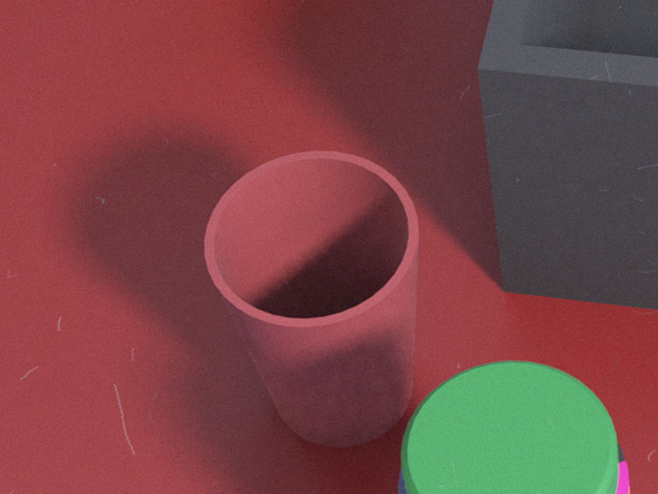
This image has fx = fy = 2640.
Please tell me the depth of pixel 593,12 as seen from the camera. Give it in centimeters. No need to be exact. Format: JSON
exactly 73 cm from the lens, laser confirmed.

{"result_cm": 73}

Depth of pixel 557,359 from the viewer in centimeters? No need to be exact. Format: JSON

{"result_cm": 67}

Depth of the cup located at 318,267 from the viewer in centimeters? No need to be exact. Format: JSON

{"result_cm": 66}

